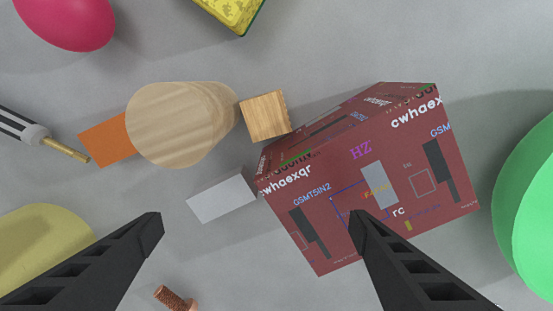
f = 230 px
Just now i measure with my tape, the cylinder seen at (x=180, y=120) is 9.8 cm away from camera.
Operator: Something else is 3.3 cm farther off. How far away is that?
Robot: That comes to 13.1 cm.
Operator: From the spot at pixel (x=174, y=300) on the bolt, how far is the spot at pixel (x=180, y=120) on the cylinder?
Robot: 19.3 cm
